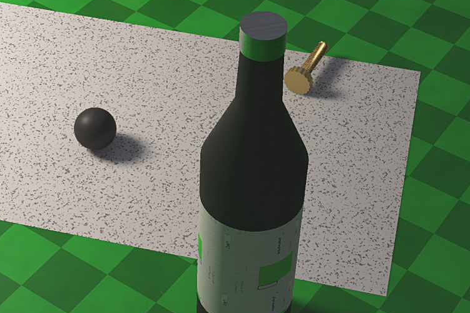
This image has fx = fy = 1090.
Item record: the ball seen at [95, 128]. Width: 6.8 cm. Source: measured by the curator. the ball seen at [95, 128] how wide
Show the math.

Real size = 6.8 cm (given)
There's nothing to calculate: the width is 6.8 cm.
